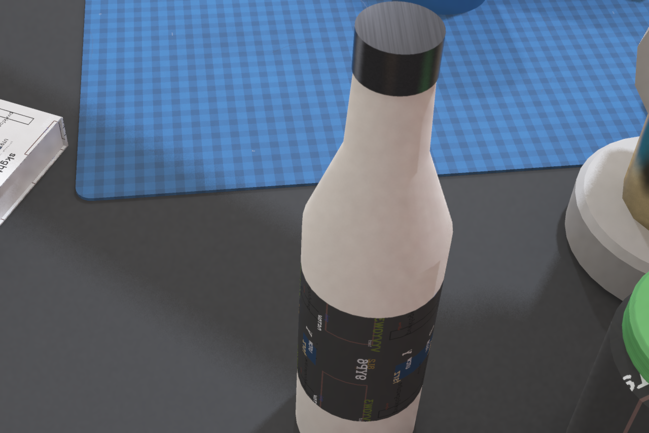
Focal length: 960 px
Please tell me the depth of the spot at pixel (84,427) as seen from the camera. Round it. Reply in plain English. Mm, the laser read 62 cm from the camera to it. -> That's 62 cm.
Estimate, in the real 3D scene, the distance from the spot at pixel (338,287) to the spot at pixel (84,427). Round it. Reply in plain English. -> I get 23 cm.
